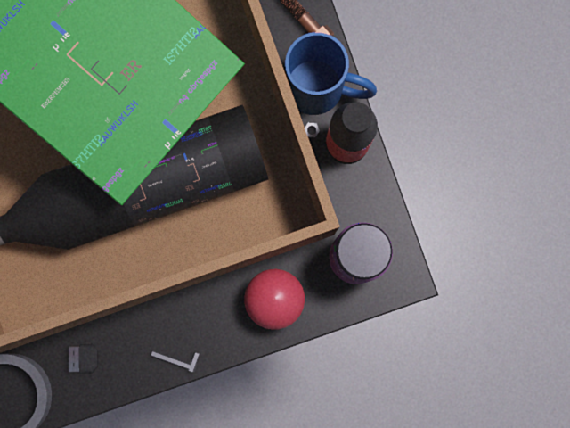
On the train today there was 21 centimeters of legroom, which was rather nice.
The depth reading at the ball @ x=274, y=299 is 106.8 centimeters.
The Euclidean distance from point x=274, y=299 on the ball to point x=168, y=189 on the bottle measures 16.3 centimeters.
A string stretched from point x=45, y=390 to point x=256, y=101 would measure 40.1 centimeters.
